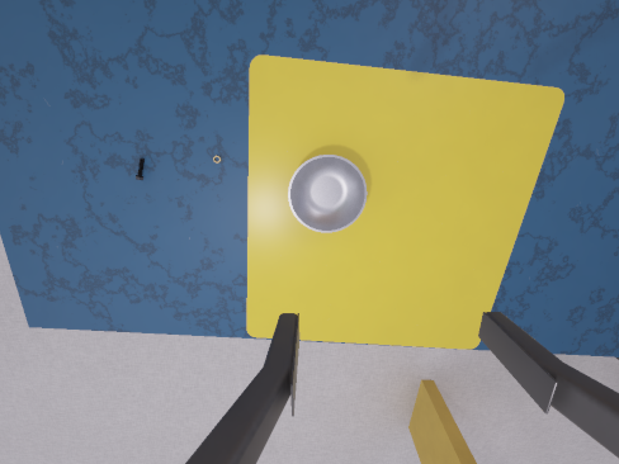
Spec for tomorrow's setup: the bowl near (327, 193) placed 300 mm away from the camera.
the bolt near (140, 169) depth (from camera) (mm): 382
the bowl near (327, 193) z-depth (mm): 395
